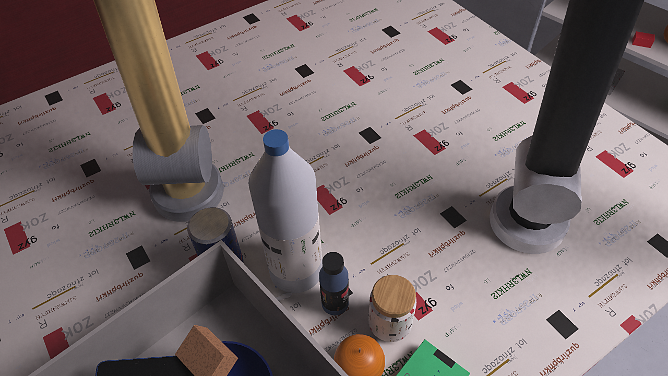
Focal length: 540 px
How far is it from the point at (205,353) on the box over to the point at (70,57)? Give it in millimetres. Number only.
811
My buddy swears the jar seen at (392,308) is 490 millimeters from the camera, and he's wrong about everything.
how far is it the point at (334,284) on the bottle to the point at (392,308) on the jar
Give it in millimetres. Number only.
88
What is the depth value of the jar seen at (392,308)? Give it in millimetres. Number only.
740
